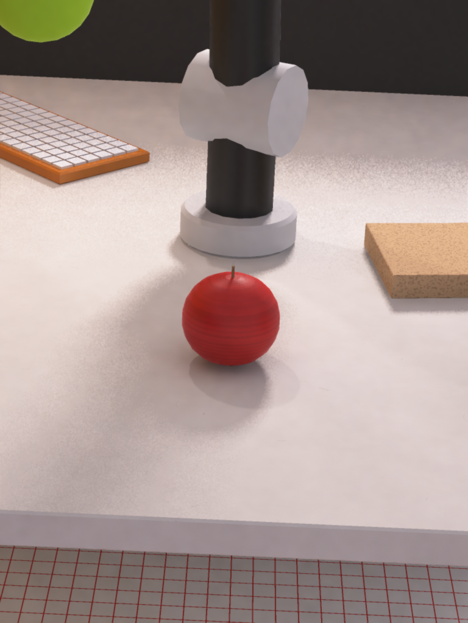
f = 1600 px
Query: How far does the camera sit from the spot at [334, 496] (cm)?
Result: 119 cm.
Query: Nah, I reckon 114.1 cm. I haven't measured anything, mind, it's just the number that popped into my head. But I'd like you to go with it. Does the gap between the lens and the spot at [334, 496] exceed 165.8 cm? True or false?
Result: False.
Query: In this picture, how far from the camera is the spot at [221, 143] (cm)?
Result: 158.2 cm.
